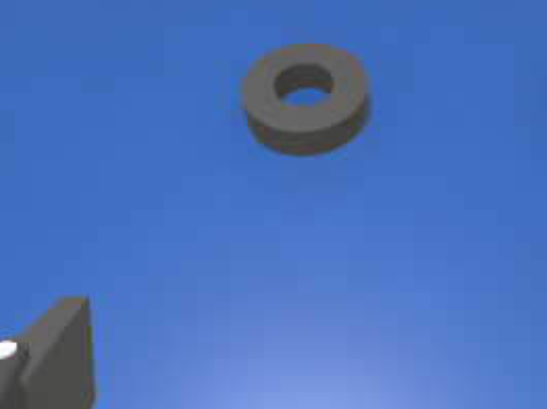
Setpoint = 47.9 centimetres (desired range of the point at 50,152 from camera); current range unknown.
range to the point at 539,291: 26.6 centimetres
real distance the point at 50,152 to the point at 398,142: 18.4 centimetres
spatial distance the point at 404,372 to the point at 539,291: 6.7 centimetres
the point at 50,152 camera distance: 34.5 centimetres
